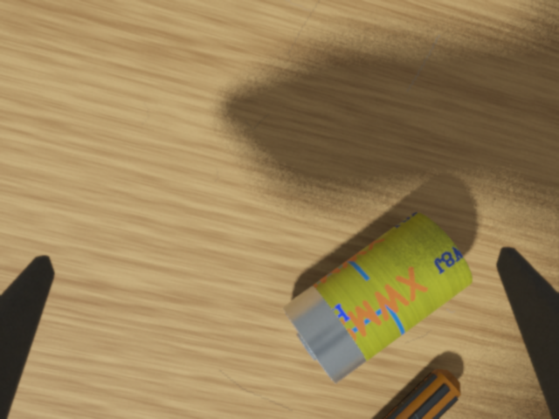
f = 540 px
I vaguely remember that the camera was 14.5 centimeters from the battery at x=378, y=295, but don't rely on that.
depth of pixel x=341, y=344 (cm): 17.9
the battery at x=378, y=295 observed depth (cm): 18.1
